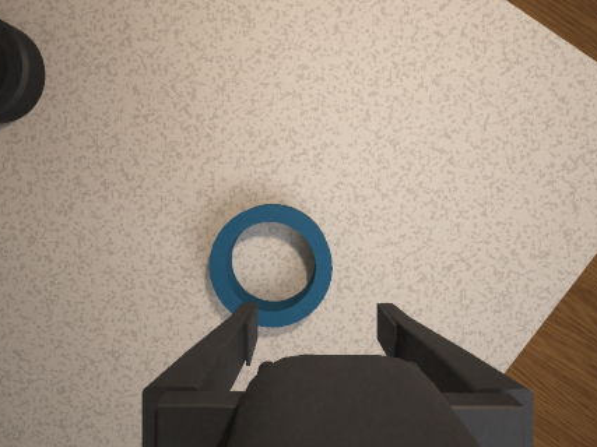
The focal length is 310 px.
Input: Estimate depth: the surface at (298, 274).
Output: The camera is separated from the surface at (298, 274) by 0.29 m.
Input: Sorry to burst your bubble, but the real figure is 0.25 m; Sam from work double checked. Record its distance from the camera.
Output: The surface at (298, 274) is at a depth of 0.25 m.
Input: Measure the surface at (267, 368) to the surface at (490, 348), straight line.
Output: The distance from the surface at (267, 368) to the surface at (490, 348) is 0.256 m.
